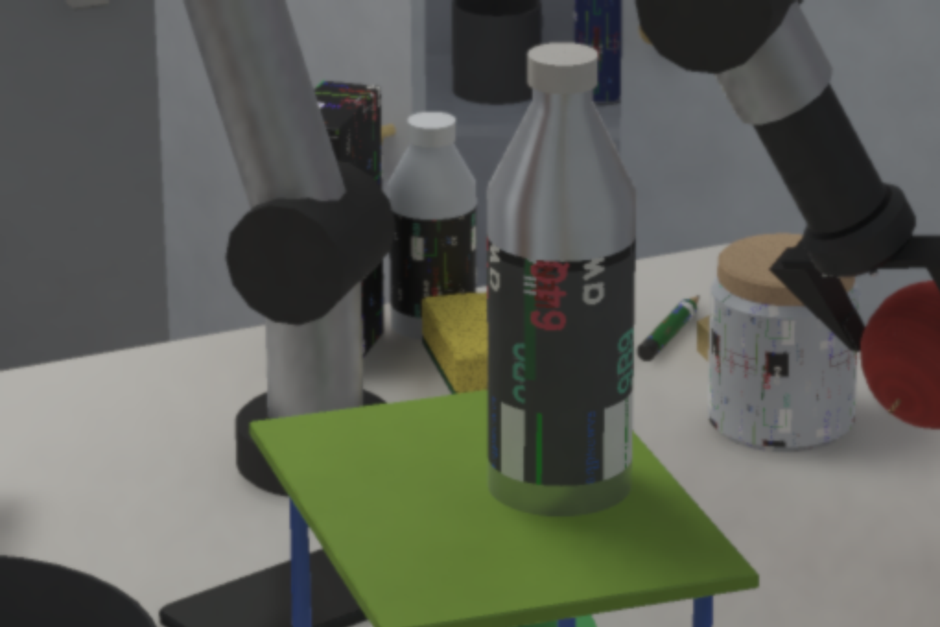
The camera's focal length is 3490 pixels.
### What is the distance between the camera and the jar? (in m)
2.06m.

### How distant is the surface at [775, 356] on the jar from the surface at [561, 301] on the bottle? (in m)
0.56m.

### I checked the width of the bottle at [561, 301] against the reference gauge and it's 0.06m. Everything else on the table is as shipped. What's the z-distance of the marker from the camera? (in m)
2.07m.

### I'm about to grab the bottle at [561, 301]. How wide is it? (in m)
0.06m.

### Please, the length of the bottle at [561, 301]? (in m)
0.2m.

